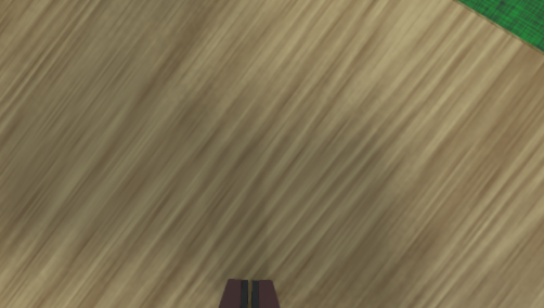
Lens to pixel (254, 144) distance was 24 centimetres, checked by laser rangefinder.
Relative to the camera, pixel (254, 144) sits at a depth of 24 centimetres.
